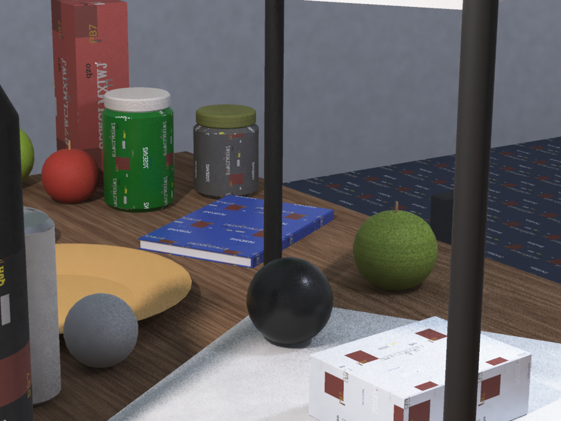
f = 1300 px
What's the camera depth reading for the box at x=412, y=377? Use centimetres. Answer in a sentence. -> Its depth is about 83 centimeters.
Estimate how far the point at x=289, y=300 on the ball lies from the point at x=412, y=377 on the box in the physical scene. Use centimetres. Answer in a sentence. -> It comes to 16.1 centimeters.
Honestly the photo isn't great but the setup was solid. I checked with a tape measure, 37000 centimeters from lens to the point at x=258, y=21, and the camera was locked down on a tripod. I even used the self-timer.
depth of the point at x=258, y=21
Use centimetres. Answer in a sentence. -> About 459.2 centimeters, going by the photo. Is 37000 centimeters a typo?
